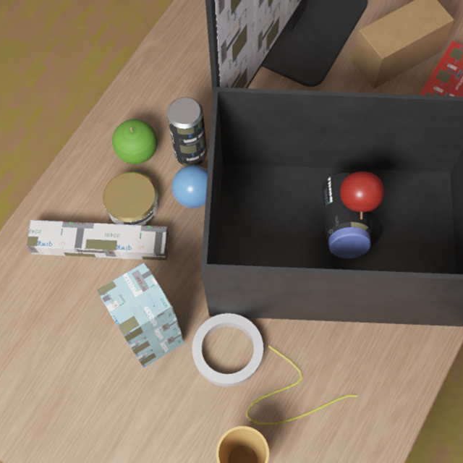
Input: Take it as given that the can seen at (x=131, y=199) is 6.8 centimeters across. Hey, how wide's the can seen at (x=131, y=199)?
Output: 6.8 centimeters
